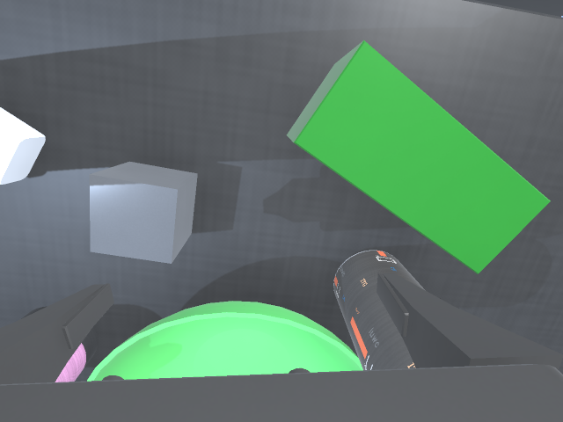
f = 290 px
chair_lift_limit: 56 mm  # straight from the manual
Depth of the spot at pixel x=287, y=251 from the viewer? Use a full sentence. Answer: The distance between the lens and the spot at pixel x=287, y=251 is 206 mm.
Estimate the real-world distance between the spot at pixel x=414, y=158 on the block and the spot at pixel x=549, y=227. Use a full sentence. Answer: From the spot at pixel x=414, y=158 on the block to the spot at pixel x=549, y=227 it is 158 mm.
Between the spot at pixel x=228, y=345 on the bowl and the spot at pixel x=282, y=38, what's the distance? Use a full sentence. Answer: In the real scene, the spot at pixel x=228, y=345 on the bowl and the spot at pixel x=282, y=38 are separated by 217 mm, point to point.
